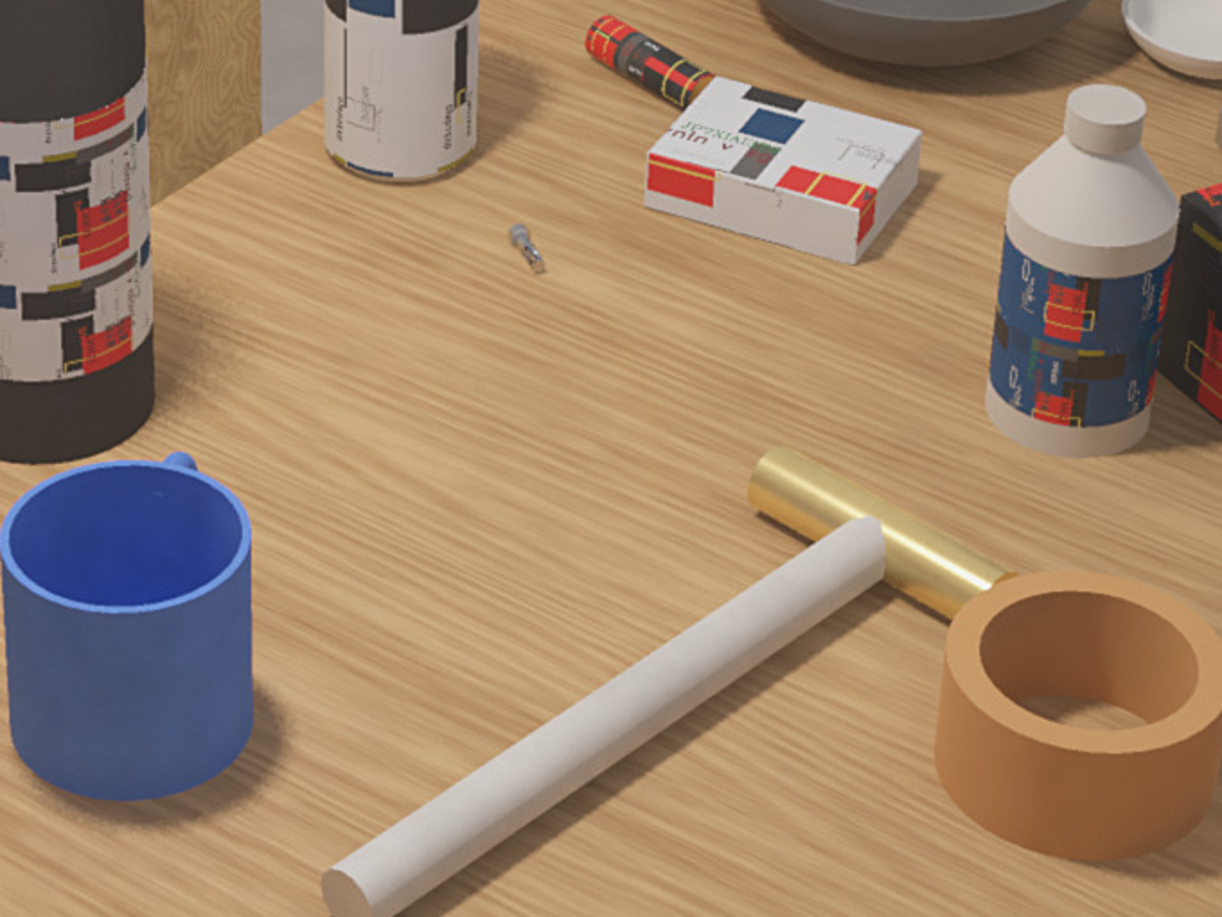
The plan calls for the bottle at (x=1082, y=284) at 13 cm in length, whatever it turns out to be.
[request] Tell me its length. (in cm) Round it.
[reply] 15 cm.
